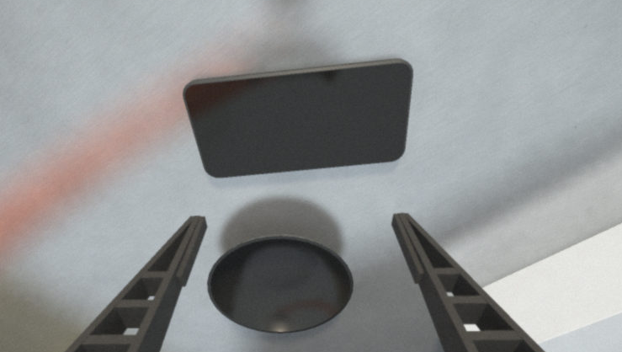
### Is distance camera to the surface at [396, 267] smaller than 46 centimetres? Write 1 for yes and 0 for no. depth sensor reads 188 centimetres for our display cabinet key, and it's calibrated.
1.

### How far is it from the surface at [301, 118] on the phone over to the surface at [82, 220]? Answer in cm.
21

